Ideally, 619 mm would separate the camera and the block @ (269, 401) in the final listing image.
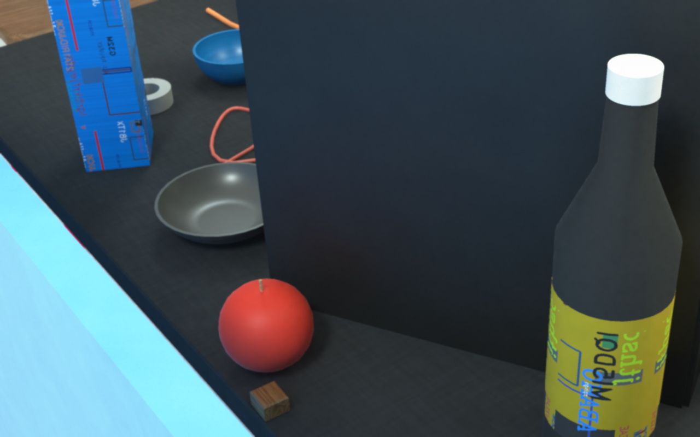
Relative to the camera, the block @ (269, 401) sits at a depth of 786 mm.
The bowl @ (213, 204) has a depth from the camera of 1039 mm.
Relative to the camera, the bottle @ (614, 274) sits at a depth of 614 mm.
